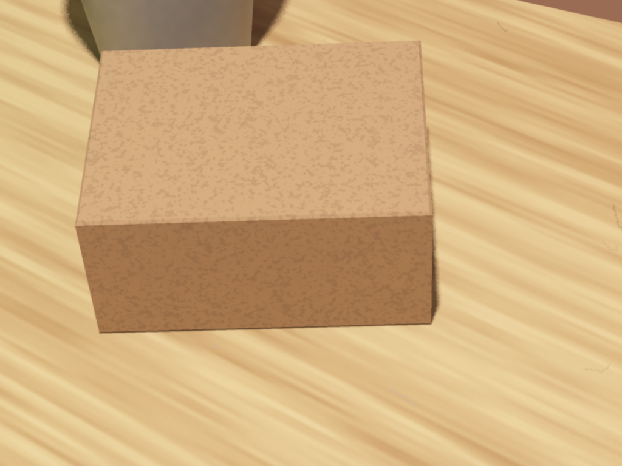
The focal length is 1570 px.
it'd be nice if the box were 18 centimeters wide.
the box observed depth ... 43.1 centimeters
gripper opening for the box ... 9.6 centimeters
